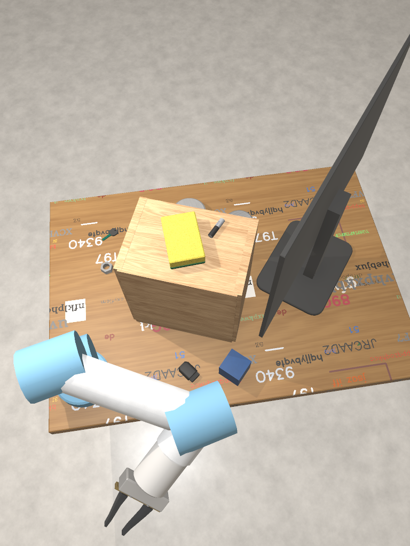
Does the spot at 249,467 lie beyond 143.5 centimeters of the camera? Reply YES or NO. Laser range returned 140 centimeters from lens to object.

NO

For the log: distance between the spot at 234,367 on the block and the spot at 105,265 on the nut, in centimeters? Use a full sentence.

From the spot at 234,367 on the block to the spot at 105,265 on the nut it is 38.1 centimeters.

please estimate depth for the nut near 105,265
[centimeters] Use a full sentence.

Measured from the camera, the nut near 105,265 is 106.8 centimeters away.

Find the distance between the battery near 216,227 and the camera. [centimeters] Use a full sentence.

Measured from the camera, the battery near 216,227 is 82.6 centimeters away.

